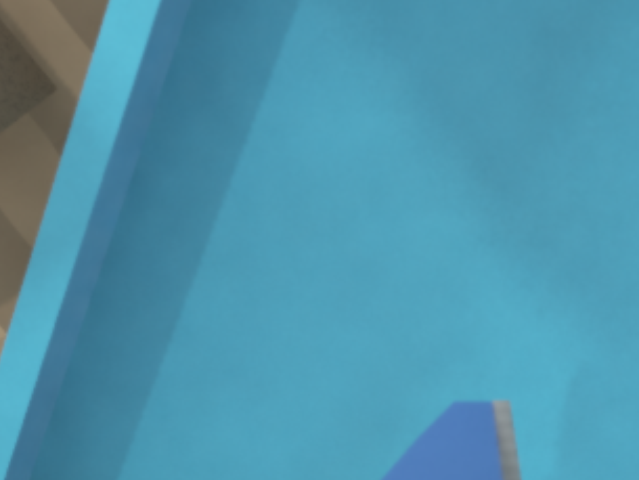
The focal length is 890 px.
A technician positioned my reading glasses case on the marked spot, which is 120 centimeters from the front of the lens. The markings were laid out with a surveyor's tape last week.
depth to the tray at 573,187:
17.8 centimeters
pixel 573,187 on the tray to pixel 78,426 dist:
12.1 centimeters
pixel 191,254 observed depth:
19 centimeters
